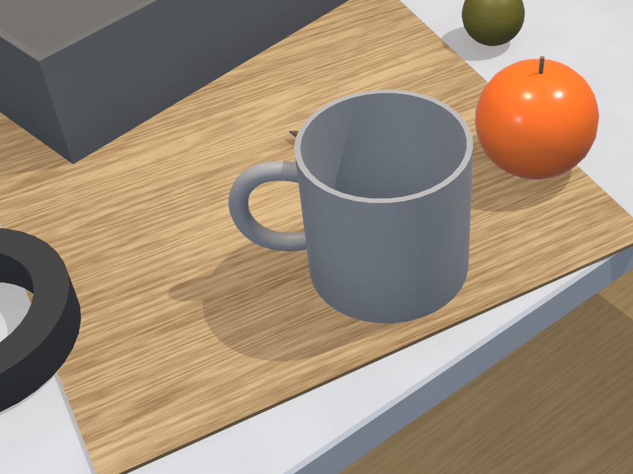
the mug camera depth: 46.1 centimeters
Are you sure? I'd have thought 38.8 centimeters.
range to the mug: 46.1 centimeters
